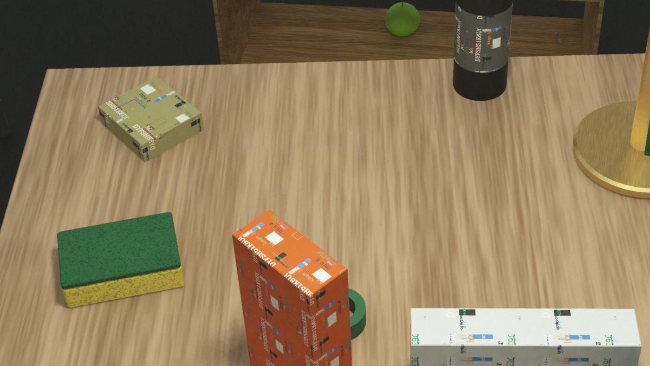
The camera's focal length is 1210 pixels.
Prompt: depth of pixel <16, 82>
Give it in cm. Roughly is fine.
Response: 283 cm

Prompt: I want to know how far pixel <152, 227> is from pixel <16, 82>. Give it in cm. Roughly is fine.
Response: 177 cm

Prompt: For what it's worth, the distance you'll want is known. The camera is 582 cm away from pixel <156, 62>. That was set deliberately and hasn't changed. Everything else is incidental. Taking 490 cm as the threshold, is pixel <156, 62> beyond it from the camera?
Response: yes

